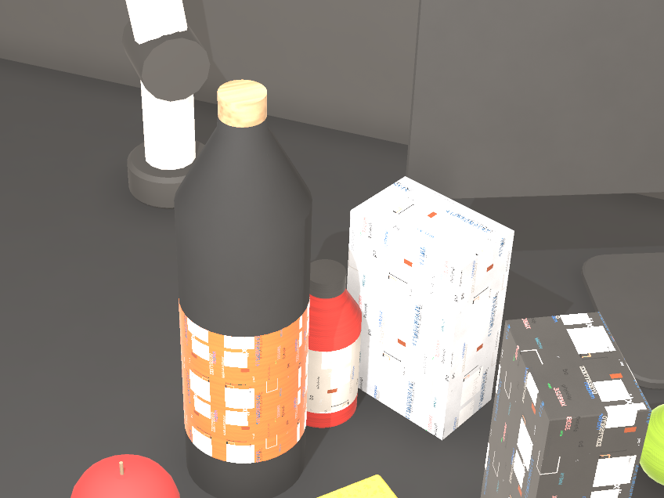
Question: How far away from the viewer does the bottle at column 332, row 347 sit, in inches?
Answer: 37.9 inches

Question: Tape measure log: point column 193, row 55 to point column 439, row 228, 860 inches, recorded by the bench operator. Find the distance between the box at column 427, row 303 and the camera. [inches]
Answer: 37.2 inches

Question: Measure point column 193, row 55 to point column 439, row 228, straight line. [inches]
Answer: It looks closer to 12.9 inches, so I'd double-check that 860 inches.

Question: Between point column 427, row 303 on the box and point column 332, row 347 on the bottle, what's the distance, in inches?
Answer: 3.1 inches

